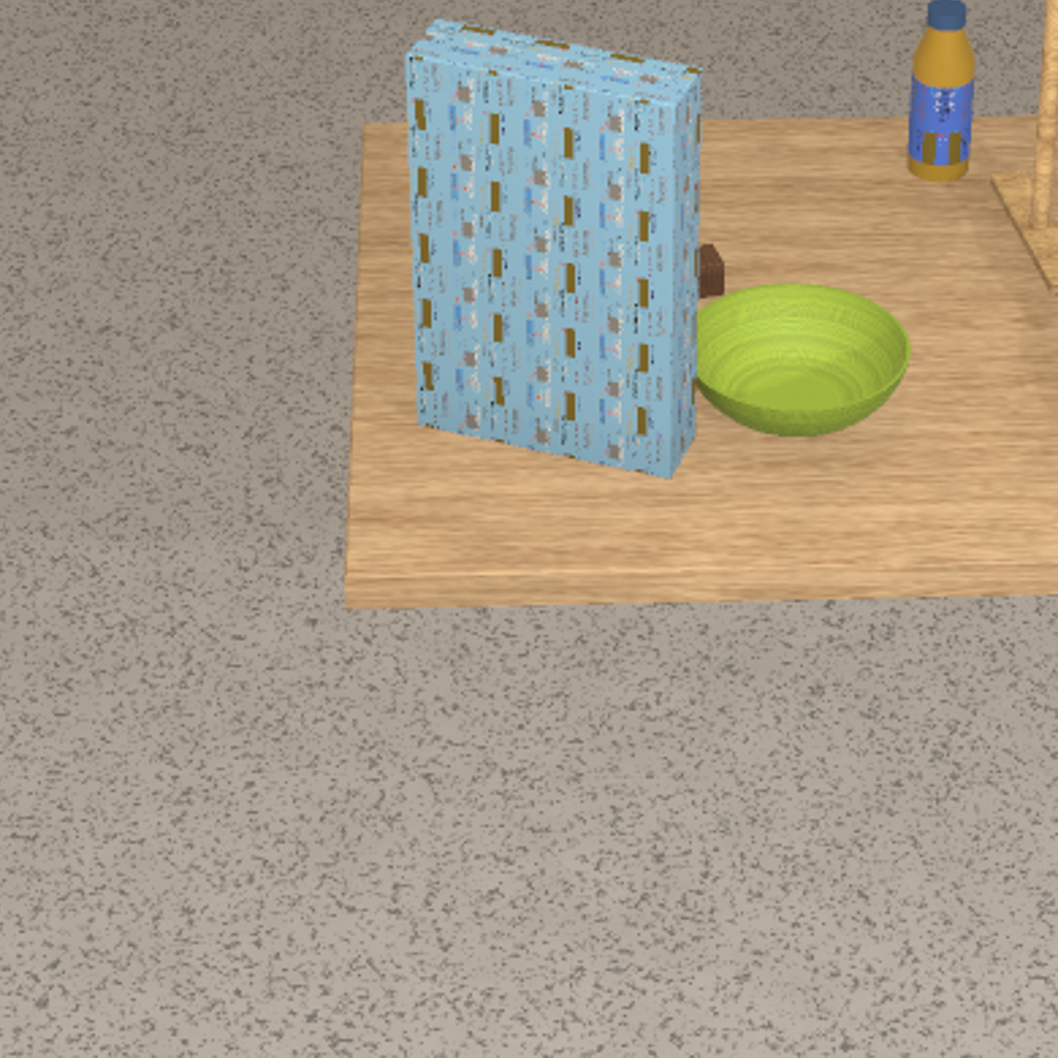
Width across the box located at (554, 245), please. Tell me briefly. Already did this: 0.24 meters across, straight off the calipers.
I'll go with the given 0.24 meters.
